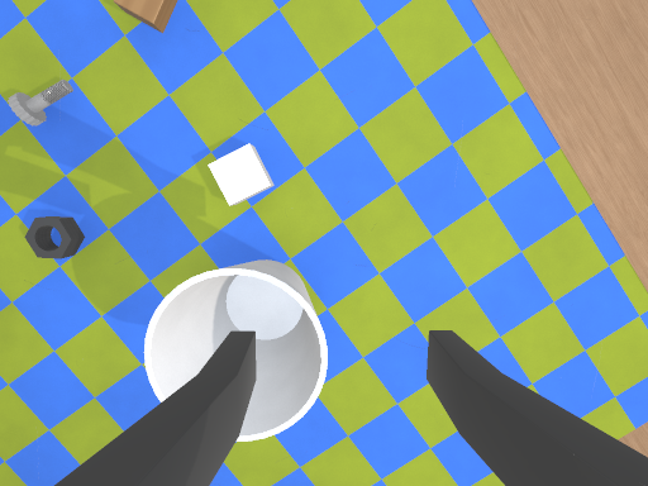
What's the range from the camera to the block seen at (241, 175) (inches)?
8.7 in.
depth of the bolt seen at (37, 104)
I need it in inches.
8.6 in.
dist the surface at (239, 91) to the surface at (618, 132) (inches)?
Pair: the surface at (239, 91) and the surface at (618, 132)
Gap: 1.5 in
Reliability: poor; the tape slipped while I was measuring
42.3 in.
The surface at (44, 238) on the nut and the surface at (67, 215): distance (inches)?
0.8 in.
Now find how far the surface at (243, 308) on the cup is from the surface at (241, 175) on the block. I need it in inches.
3.5 in.
